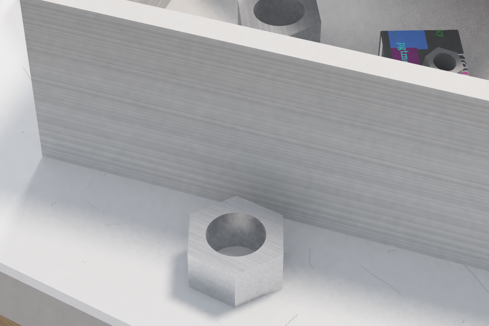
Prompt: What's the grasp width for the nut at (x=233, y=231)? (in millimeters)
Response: Something like 32 millimeters.

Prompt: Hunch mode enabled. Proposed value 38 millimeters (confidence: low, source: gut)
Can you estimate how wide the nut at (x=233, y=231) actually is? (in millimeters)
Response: That'd be about 32 millimeters.

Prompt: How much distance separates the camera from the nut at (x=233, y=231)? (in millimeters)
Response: About 449 millimeters from the camera.

